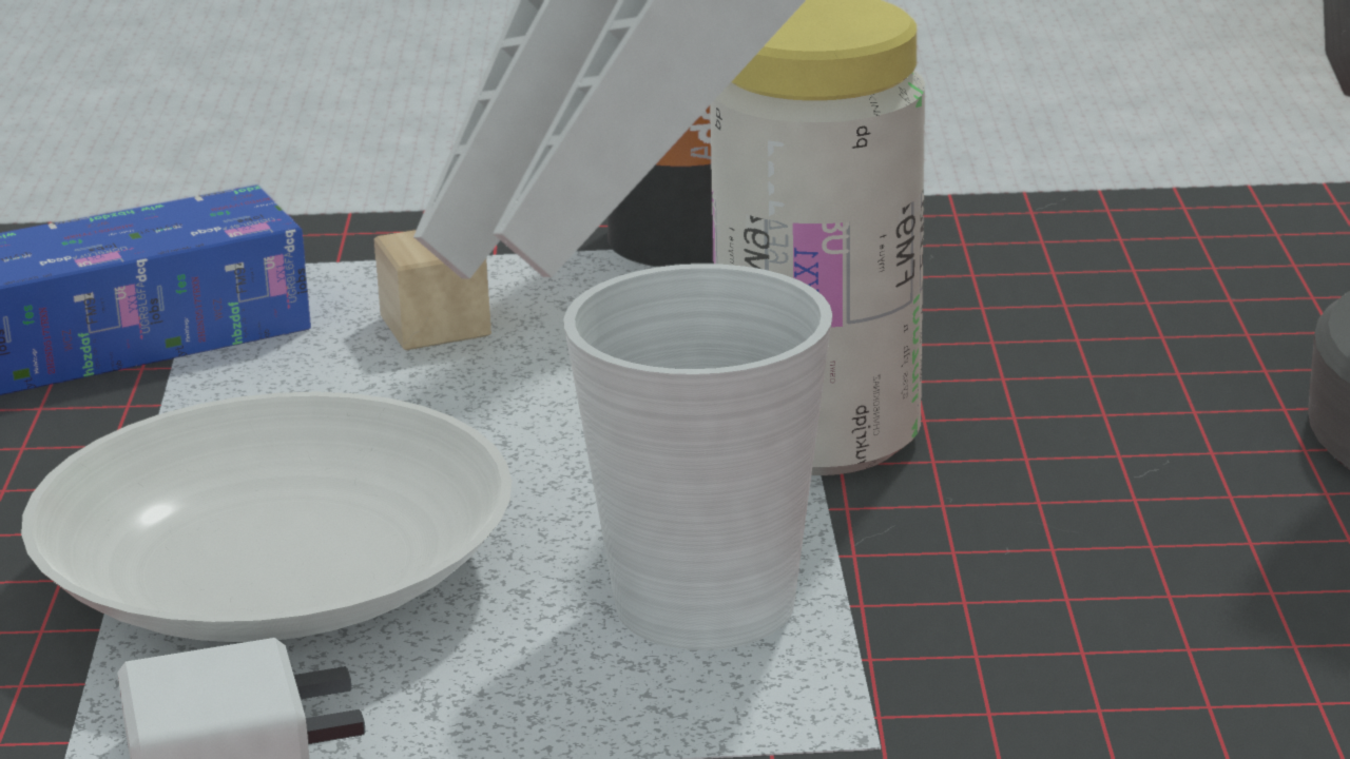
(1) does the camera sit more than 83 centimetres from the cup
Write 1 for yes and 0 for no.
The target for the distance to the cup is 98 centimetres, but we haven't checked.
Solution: 0
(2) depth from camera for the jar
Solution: Roughly 78.6 centimetres
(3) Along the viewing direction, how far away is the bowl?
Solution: Roughly 81 centimetres
